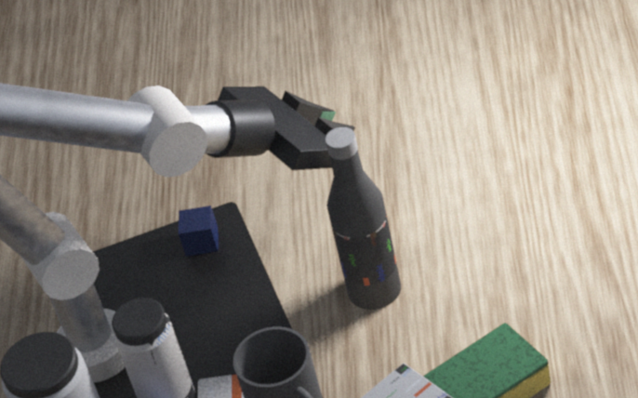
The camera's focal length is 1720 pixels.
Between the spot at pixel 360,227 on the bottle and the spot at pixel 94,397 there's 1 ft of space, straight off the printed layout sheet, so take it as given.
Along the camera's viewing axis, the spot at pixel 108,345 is 5.7 ft out.
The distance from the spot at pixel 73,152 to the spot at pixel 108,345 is 1.1 ft.
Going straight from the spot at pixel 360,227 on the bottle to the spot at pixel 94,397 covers 1 ft.
